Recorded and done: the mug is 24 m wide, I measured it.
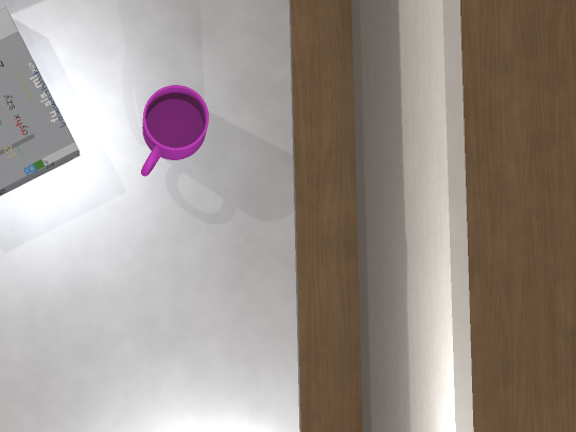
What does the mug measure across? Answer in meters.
24 m can't be right. It looks like about 0.08 m.

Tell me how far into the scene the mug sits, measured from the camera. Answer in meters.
approx. 2.78 m

